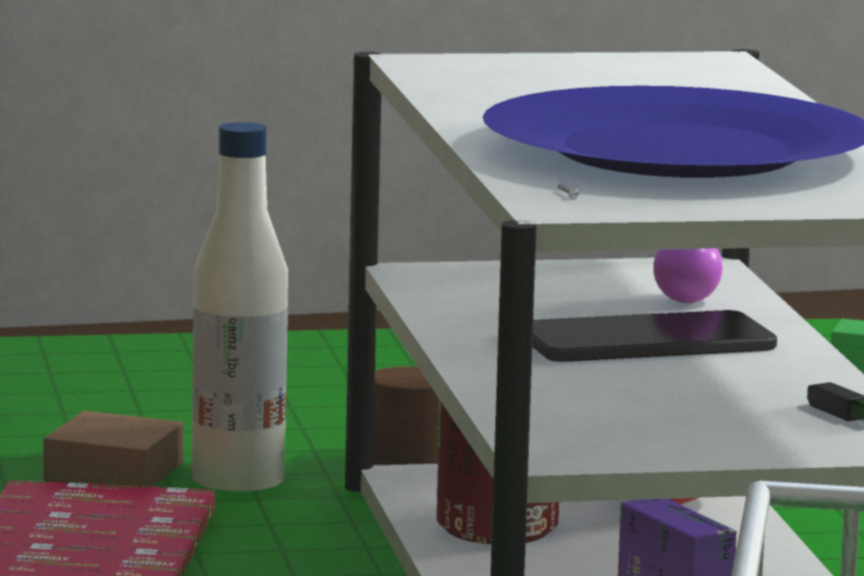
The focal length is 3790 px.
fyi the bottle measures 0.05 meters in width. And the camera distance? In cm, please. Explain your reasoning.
Real size = 5.0 cm (from the question)
Edges: (193, 306), (287, 307)
Size in the image = √((287 - 193)² + (307 - 306)²) = 94 px
Depth = focal length × real size / size in the image = 3790 × 5.0 / 94 = 201.6 cm
